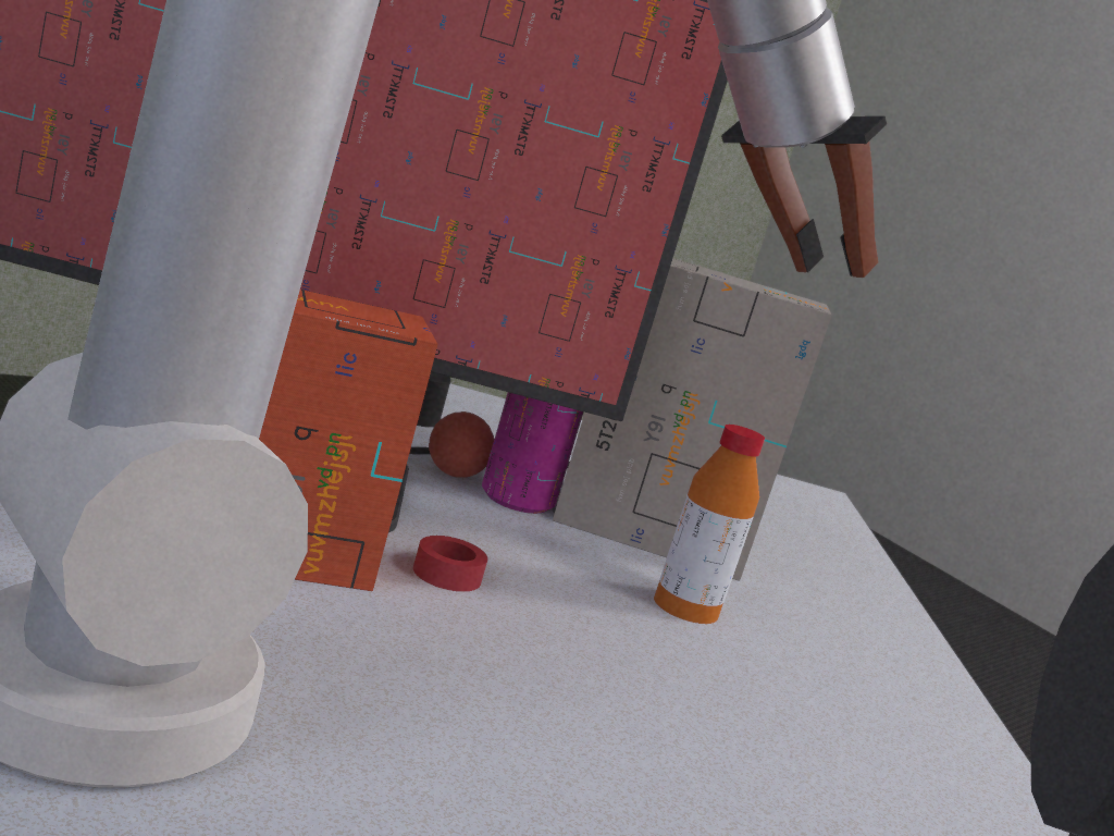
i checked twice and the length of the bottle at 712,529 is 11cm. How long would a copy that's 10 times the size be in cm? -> It works out to 110cm.
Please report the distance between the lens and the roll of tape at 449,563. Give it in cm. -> The depth is 61.3cm.
